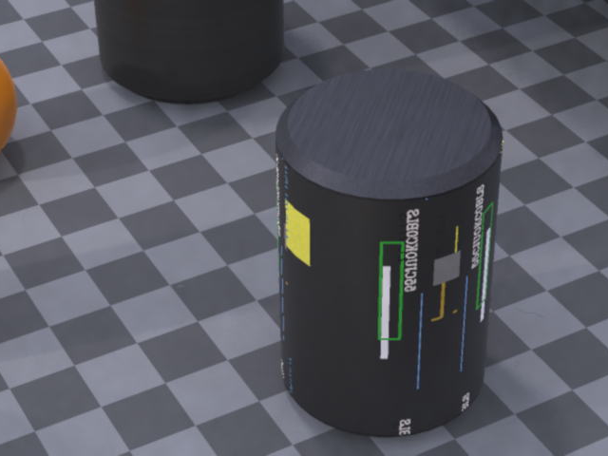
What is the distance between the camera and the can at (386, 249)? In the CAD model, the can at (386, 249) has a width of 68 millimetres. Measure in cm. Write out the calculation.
Real size ≈ 6.8 cm (your figure)
Opposite edges: (278, 253), (493, 253)
Size in pixels = 493 − 278 = 215 px
Focal length ≈ 1570 px
Distance from the camera = focal length × real size ÷ size in pixels = 1570 × 6.8 ÷ 215 = 49.7 cm
